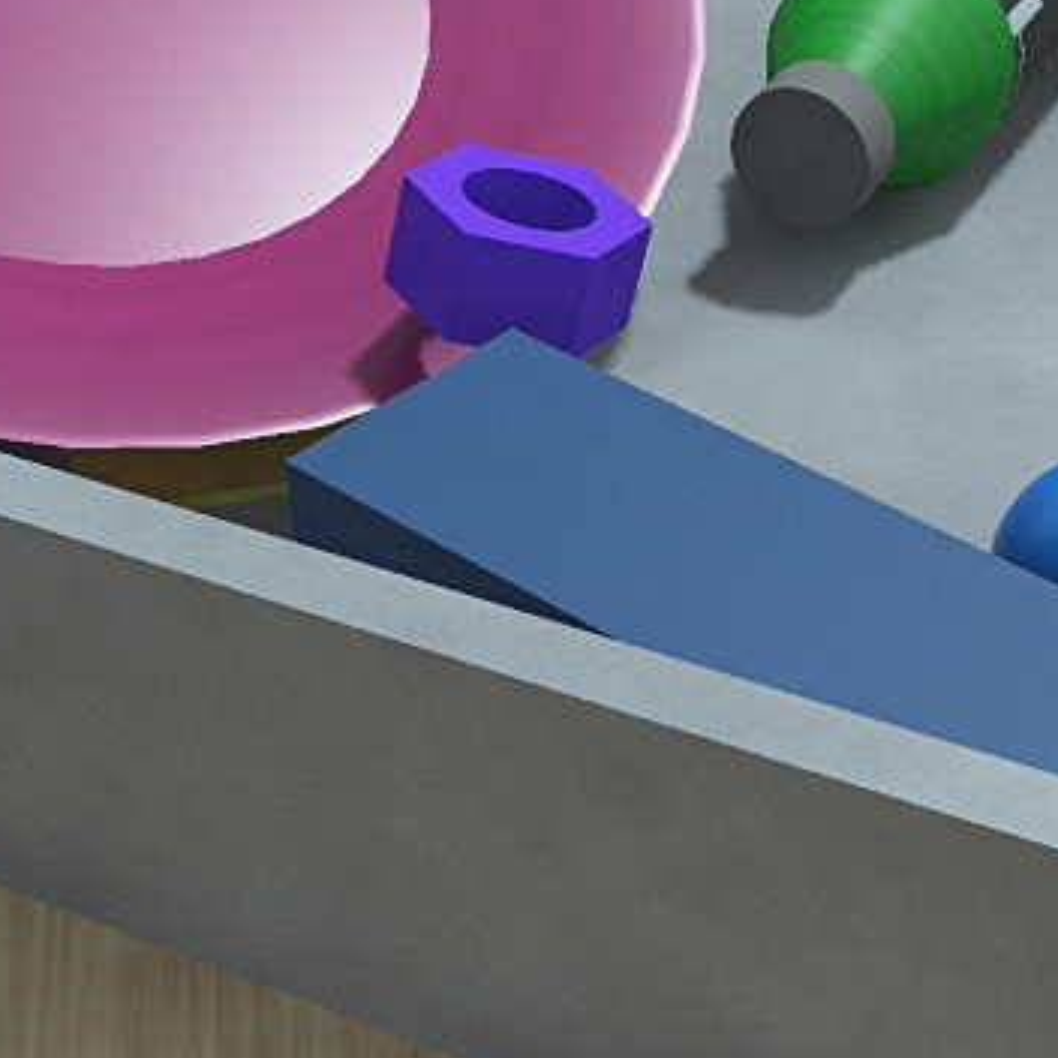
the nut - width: 1.7 inches
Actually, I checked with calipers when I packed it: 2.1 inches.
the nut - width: 2.1 inches
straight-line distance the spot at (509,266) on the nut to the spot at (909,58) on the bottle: 6.2 inches
